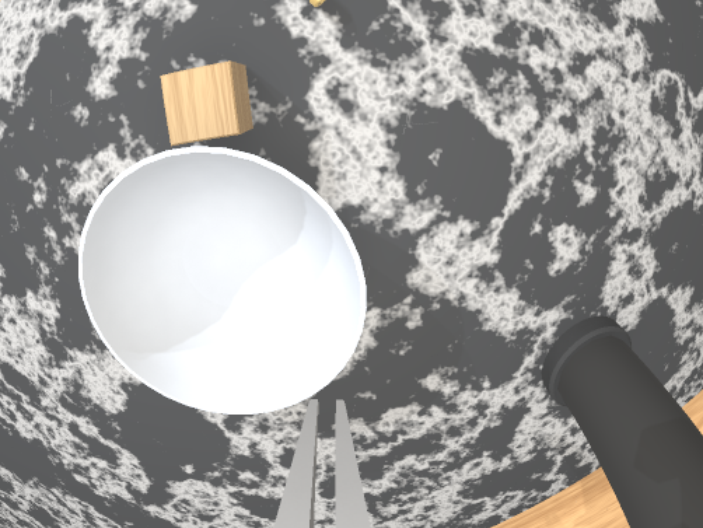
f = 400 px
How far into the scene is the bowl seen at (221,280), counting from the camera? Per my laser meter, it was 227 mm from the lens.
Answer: That's given as 227 mm.
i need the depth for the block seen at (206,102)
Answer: Depth: 158 mm.
